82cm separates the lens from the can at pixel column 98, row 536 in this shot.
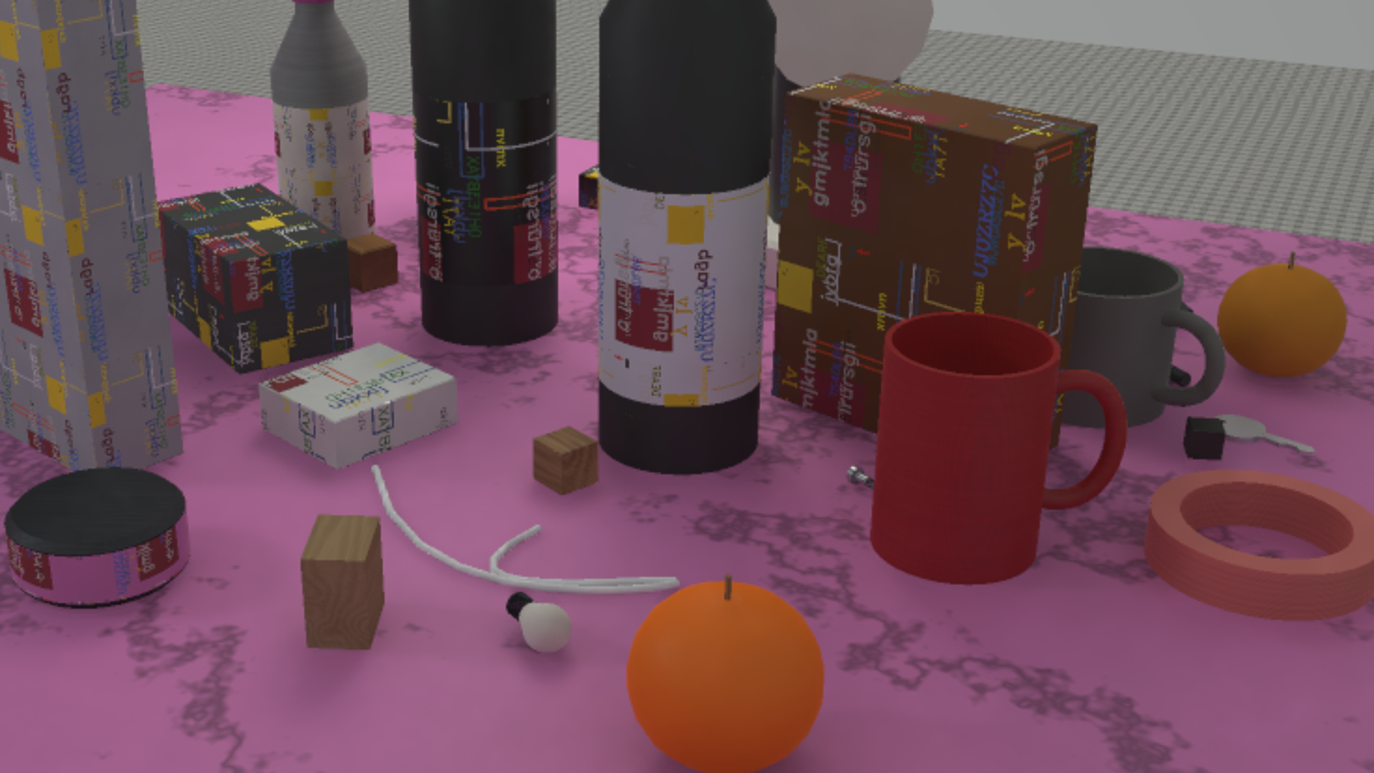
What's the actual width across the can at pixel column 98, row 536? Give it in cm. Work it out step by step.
Depth = 82.0 cm, as given
Opposite edges: (7, 550), (187, 525)
Size in the image = √((187 − 7)² + (550 − 525)²) = 182 px
Focal length ≈ 1760 px
Physical size = depth × size in the image / focal length = 82.0 × 182 / 1760 = 8.5 cm
